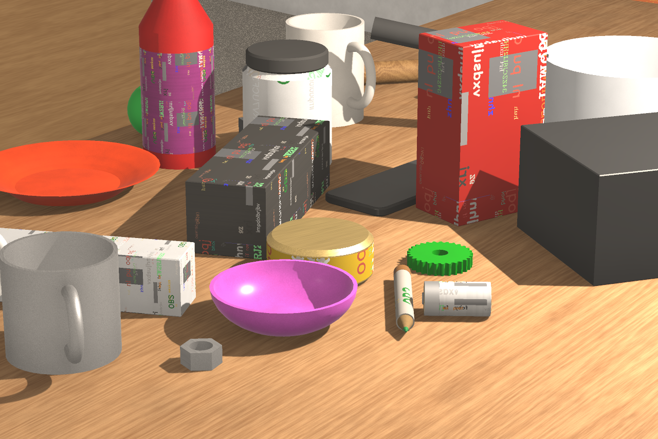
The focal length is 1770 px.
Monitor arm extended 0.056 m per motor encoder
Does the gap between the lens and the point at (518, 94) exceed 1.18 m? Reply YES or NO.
YES
